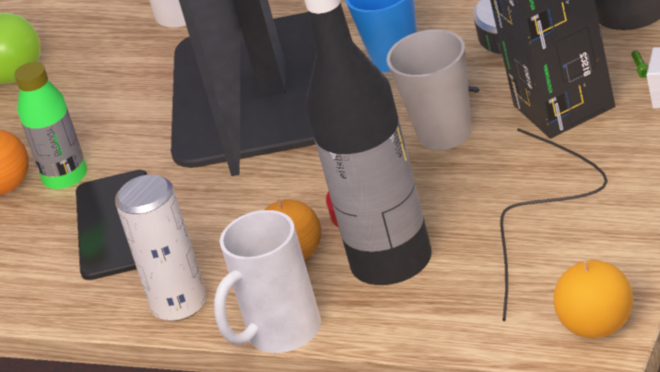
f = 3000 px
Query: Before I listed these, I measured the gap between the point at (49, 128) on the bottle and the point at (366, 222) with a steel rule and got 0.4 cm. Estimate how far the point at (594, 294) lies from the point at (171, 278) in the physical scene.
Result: It's about 0.4 m.
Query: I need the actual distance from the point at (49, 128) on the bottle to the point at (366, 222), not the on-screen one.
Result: That 0.4 cm doesn't fit this picture. I'd estimate 0.4 m.
